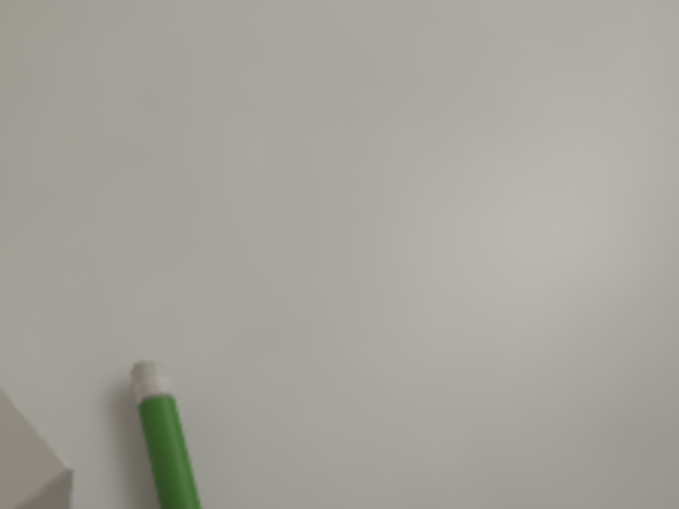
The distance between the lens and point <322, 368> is 9.2 in.
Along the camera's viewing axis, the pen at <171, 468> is 7.6 in out.
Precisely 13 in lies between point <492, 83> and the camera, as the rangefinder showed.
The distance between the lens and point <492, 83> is 13 in.
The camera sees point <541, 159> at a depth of 12.3 in.
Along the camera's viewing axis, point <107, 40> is 11.1 in out.
